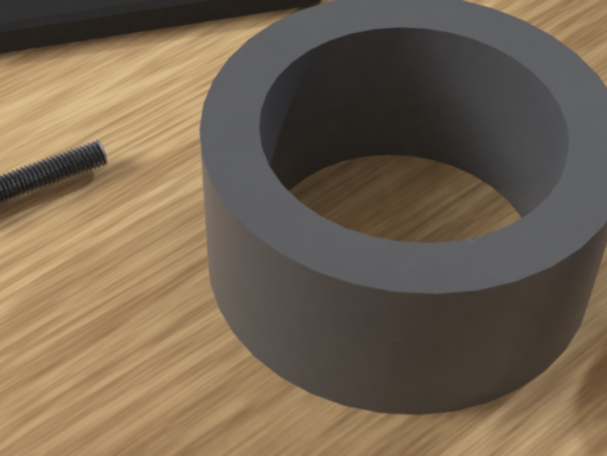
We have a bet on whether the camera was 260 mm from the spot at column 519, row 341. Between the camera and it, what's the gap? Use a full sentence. The spot at column 519, row 341 has a depth from the camera of 289 mm.
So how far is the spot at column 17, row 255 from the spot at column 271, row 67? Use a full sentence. The Euclidean distance from the spot at column 17, row 255 to the spot at column 271, row 67 measures 88 mm.
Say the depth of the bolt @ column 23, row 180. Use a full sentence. The bolt @ column 23, row 180 sits 339 mm from the camera.
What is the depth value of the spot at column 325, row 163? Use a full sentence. Seen from the camera, the spot at column 325, row 163 lies at a depth of 356 mm.
